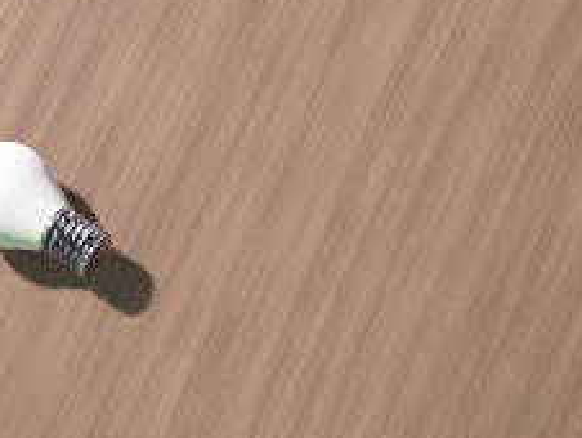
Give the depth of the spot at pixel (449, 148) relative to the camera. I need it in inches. About 8.3 inches.
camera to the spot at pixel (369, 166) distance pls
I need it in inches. About 8.2 inches.
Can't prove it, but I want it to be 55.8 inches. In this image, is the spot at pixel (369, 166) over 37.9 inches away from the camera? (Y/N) N.
